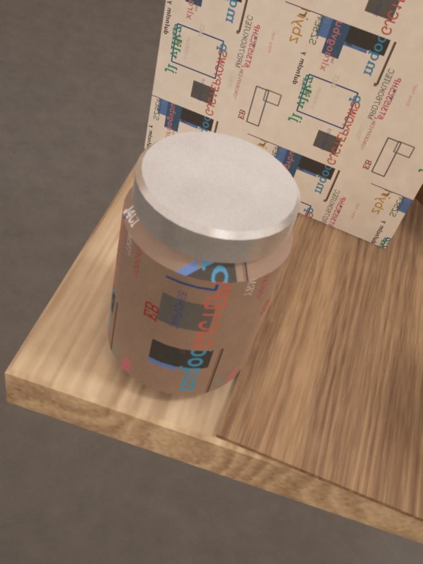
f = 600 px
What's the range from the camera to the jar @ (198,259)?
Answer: About 20.8 cm.
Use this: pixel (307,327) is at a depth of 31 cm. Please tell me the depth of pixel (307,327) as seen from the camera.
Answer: 31 cm.
